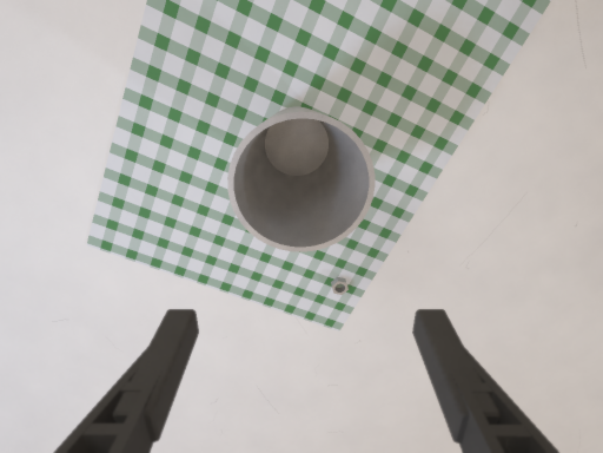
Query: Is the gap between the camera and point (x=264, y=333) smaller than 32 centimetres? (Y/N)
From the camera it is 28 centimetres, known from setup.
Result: Y.
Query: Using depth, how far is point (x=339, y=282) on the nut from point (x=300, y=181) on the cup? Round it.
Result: About 8 centimetres.
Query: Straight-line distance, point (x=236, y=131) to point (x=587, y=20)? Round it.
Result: About 20 centimetres.
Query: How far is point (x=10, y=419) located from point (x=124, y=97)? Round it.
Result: About 29 centimetres.
